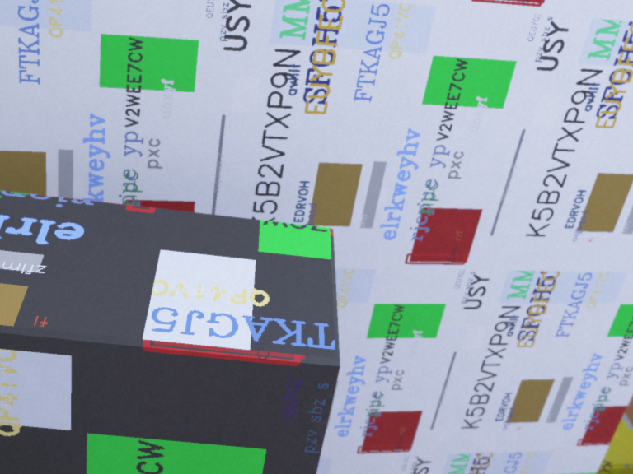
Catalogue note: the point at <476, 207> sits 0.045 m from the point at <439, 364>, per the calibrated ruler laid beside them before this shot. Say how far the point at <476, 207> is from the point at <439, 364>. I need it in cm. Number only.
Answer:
4.5
